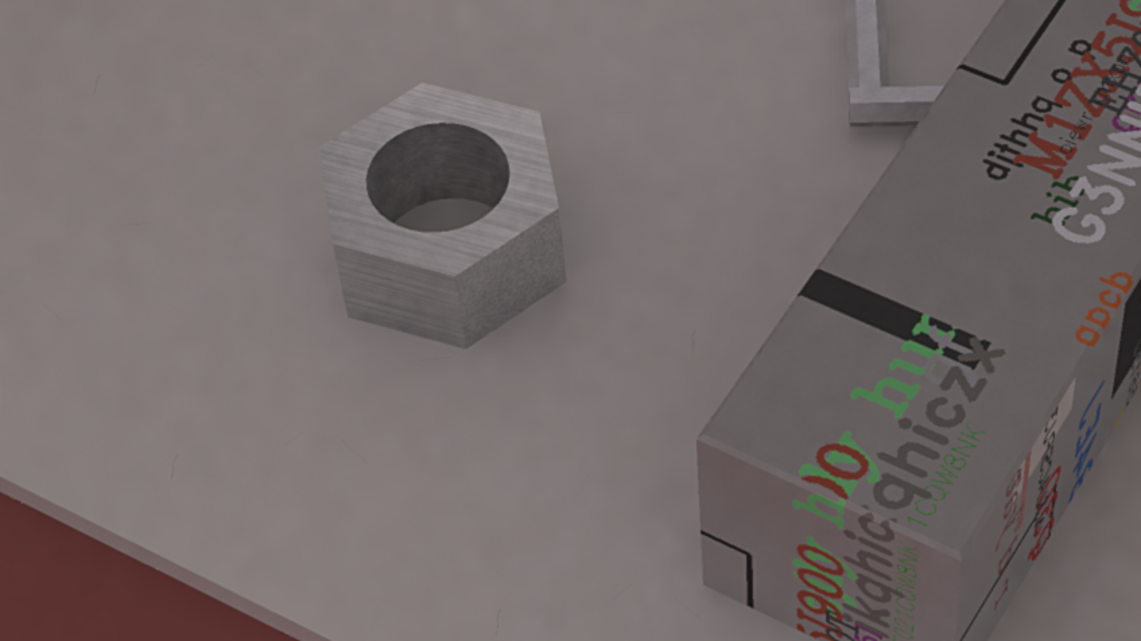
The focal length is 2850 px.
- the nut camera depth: 19.8 inches
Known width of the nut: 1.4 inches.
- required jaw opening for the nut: 1.4 inches
